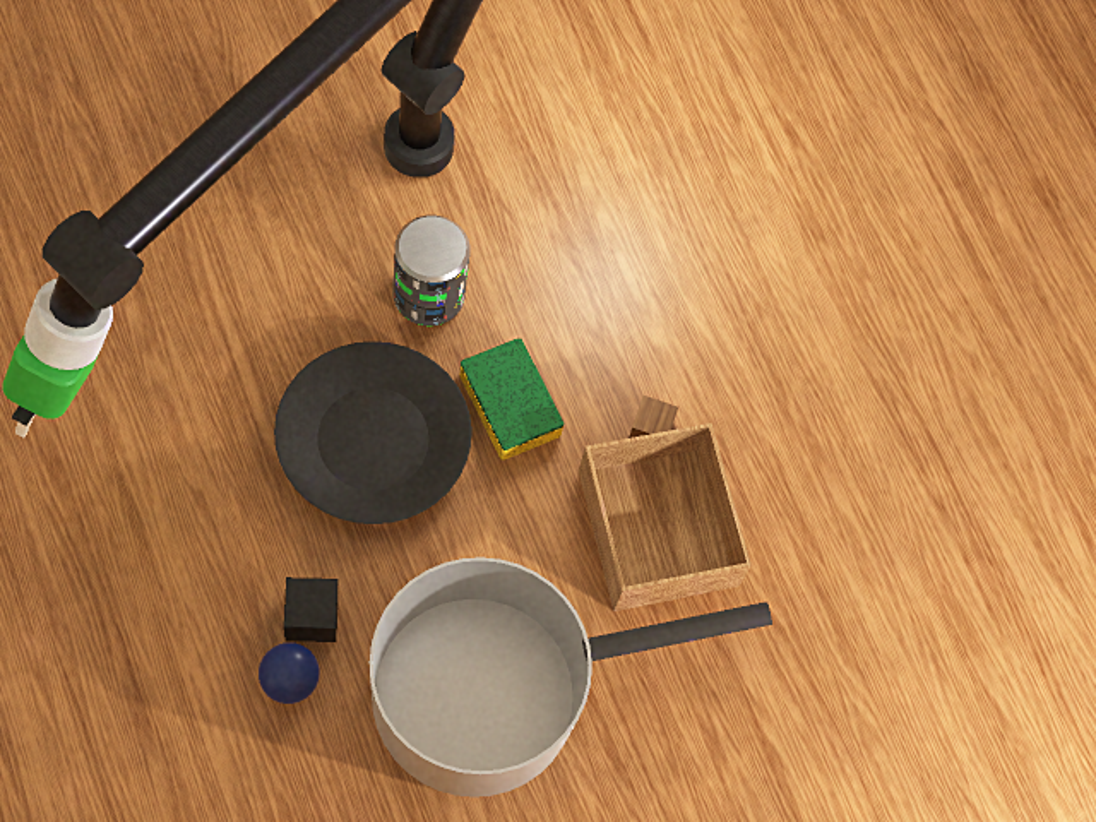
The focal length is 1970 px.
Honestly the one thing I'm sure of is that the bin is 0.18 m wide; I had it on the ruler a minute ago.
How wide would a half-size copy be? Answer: 0.09 m
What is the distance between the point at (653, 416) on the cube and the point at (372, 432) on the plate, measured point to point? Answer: 0.36 m
